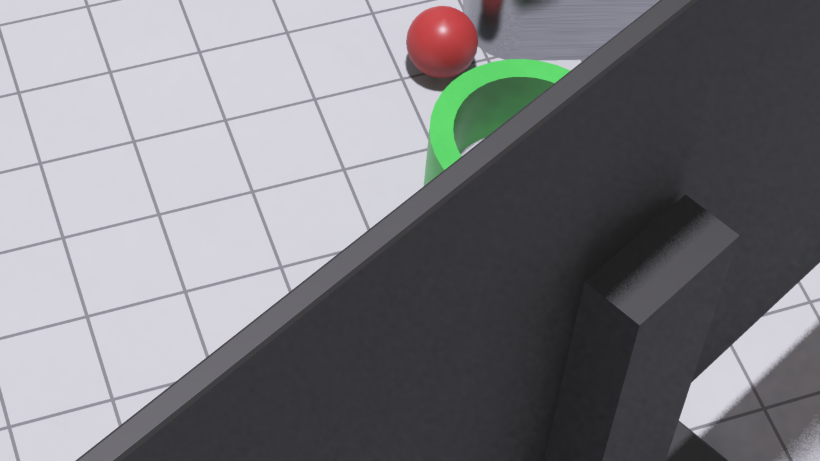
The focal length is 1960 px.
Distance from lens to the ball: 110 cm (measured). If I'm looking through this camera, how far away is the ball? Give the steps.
Distance = 110.0 cm (as stated)
Answer: 110.0 cm
